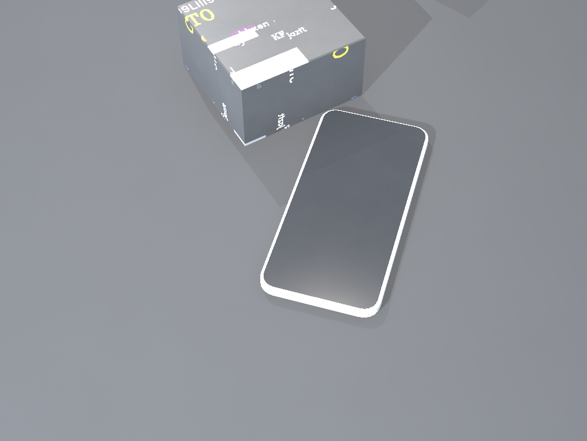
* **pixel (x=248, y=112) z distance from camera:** 26.2 inches.
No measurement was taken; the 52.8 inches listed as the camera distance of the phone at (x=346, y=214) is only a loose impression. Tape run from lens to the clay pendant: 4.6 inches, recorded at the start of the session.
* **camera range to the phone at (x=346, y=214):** 25.3 inches.
